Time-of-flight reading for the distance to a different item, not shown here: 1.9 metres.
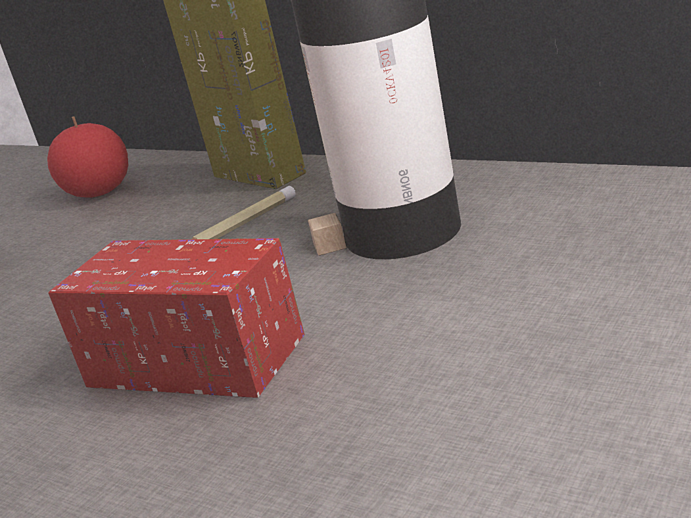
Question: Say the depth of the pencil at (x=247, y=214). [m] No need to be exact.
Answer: About 0.75 metres.

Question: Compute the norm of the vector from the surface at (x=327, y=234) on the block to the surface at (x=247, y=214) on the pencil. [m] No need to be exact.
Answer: Straight line: 0.11 metres.

